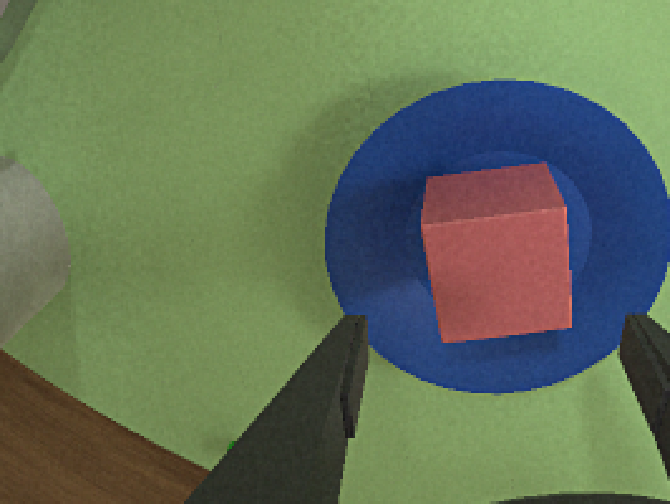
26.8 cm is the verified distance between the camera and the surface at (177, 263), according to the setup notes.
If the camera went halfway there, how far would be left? 13.4 cm.
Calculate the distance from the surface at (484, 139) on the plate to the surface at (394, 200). 4.4 cm.
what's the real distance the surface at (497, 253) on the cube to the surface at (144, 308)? 19.5 cm.
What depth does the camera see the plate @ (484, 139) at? 20.2 cm.
